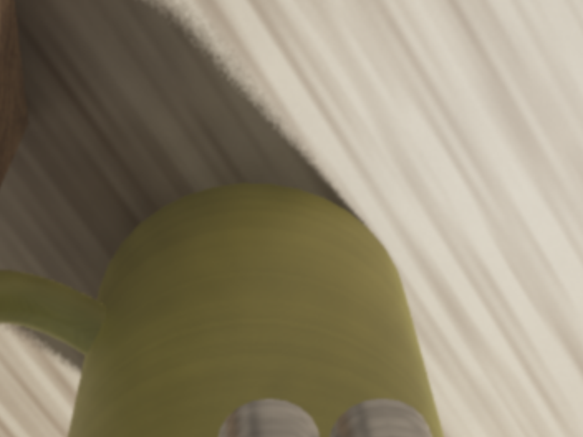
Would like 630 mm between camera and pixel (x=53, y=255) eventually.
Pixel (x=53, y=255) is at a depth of 248 mm.
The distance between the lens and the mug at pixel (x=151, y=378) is 185 mm.
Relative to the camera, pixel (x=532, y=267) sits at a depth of 254 mm.
